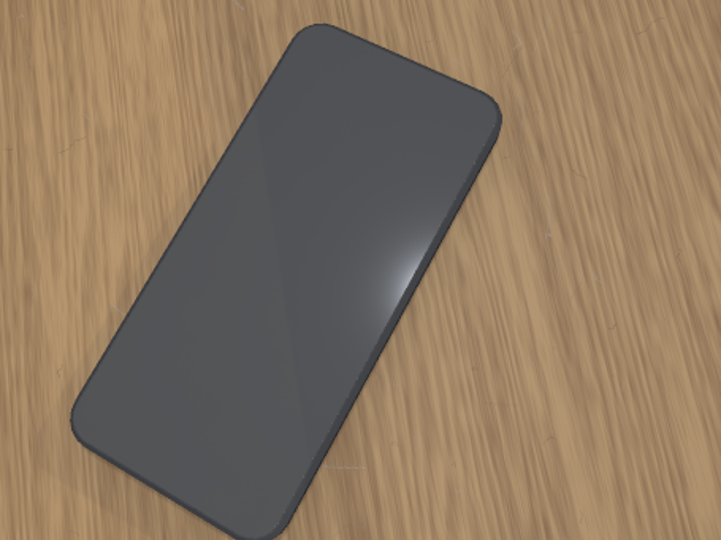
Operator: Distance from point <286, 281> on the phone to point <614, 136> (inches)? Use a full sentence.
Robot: Going straight from point <286, 281> on the phone to point <614, 136> covers 4.4 inches.
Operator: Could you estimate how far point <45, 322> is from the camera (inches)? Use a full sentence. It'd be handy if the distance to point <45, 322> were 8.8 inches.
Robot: Point <45, 322> sits 8.9 inches from the camera.
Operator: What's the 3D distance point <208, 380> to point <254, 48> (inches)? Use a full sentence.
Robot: The Euclidean distance from point <208, 380> to point <254, 48> measures 4.5 inches.
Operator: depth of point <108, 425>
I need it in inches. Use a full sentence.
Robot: The camera is separated from point <108, 425> by 8.2 inches.
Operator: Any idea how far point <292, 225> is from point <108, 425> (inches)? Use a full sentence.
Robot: Taking depth into account, point <292, 225> and point <108, 425> are 3.2 inches apart.
